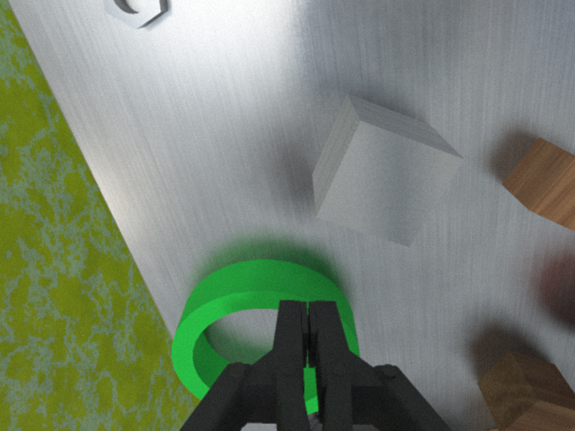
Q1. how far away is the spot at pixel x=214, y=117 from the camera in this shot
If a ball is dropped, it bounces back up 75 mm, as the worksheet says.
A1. 163 mm

